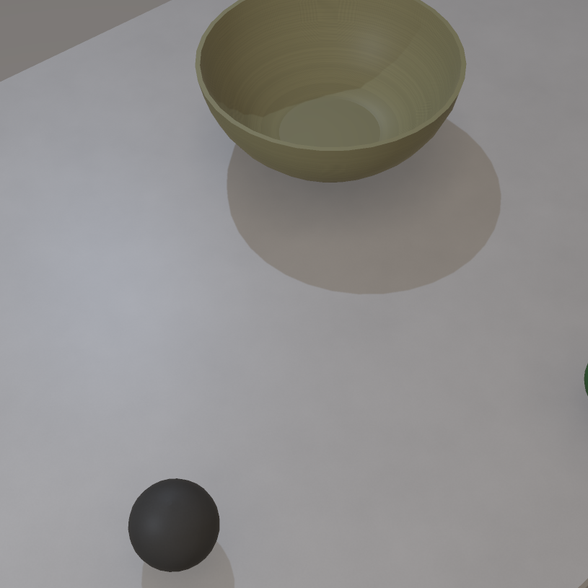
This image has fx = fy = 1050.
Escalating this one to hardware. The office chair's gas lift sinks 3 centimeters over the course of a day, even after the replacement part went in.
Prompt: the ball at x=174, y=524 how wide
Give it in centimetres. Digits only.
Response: 4.2

